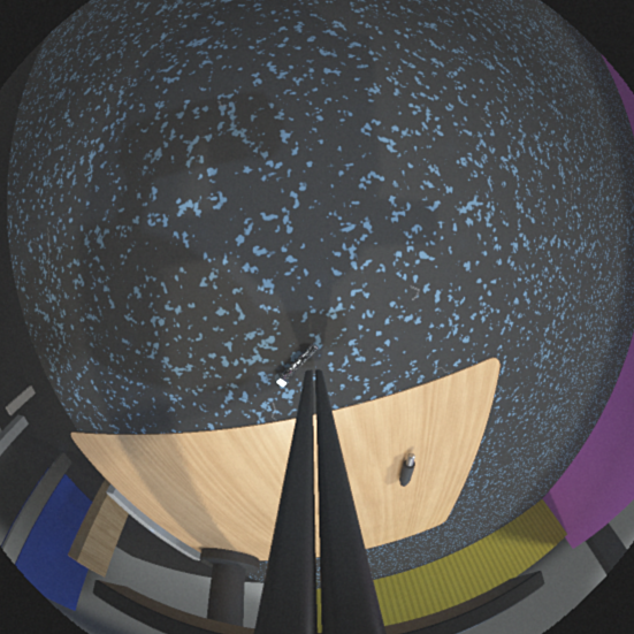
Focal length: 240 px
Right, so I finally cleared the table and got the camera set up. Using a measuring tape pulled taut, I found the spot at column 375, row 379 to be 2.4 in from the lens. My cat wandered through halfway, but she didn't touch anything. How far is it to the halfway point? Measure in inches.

1.2 in

